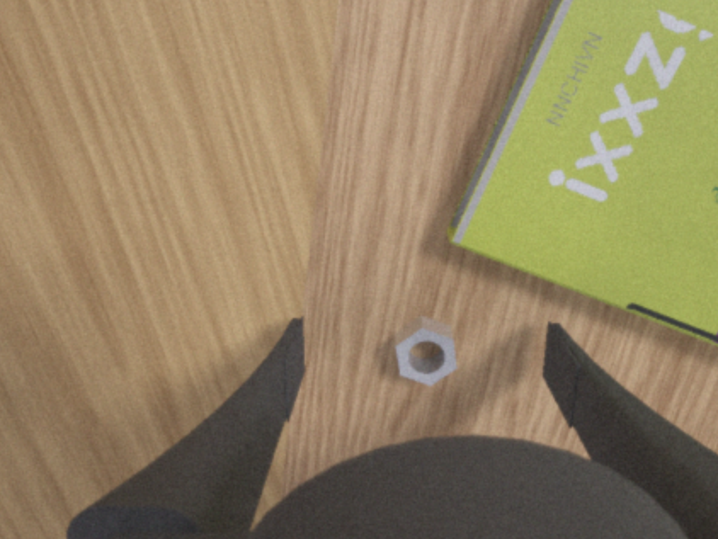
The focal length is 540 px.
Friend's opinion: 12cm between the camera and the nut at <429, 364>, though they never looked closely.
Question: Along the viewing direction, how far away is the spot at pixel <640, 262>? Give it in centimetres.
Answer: around 13.5cm

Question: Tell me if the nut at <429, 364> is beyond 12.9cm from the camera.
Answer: yes

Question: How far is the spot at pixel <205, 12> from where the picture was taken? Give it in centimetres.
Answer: around 13.3cm

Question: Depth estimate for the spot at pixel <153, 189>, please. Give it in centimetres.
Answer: around 15cm

